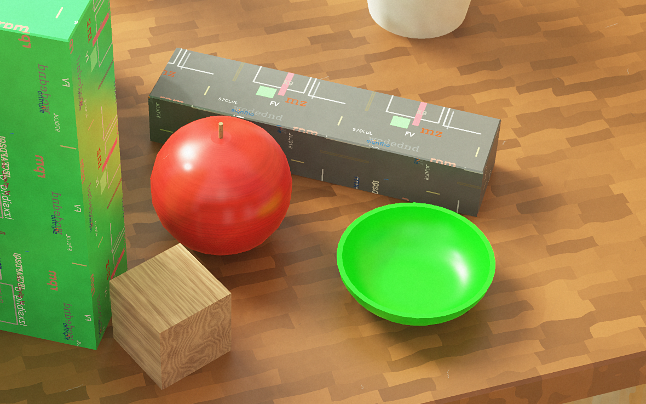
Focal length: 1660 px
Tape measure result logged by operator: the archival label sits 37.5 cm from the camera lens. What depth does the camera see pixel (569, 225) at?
98.8 cm
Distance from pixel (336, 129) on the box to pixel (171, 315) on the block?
18 cm
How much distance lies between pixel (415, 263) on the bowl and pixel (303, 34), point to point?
22.1 cm
